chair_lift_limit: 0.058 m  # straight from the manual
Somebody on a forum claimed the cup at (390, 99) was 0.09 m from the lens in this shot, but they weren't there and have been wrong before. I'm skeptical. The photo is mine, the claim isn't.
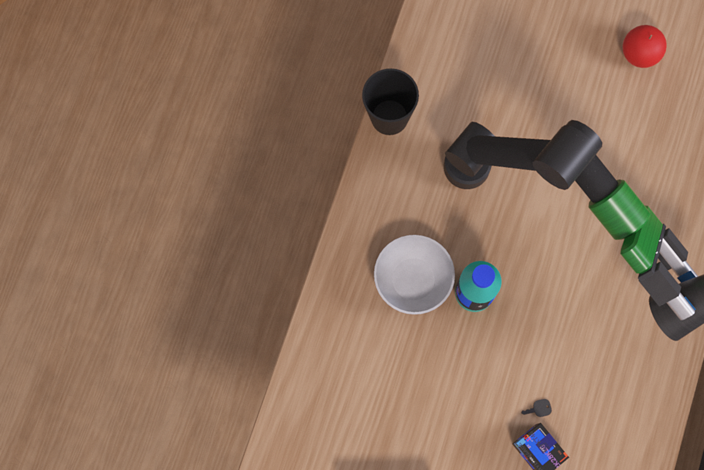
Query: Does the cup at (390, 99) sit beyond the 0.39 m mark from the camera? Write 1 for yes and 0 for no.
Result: 1
